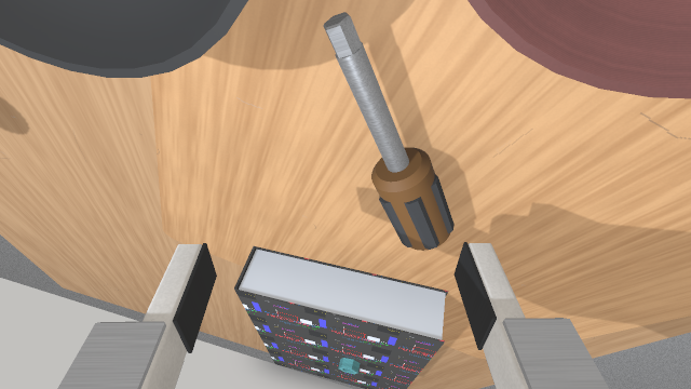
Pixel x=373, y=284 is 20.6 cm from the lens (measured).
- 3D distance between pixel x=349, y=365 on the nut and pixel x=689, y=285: 19.1 cm
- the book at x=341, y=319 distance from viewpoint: 19.6 cm
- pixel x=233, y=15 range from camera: 6.5 cm
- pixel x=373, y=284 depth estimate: 20.6 cm
